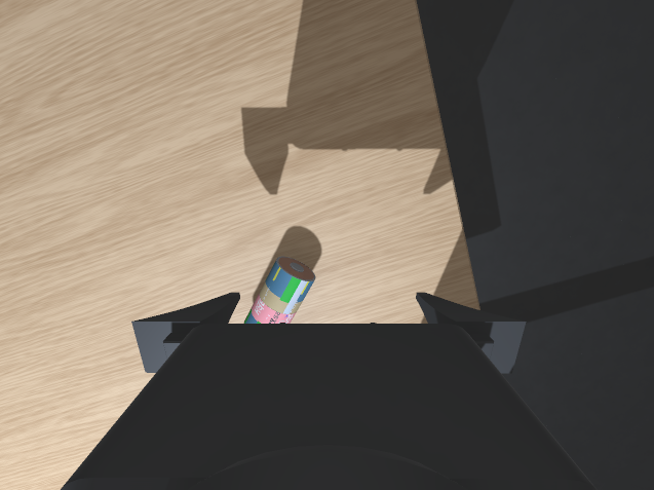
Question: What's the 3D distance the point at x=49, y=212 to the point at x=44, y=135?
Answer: 5.7 cm

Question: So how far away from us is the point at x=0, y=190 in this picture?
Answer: 19.3 cm

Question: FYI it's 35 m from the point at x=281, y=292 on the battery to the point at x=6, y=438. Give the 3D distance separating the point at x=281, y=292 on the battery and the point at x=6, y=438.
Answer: Roughly 35 cm. The 35 m figure must have the wrong number or unit.

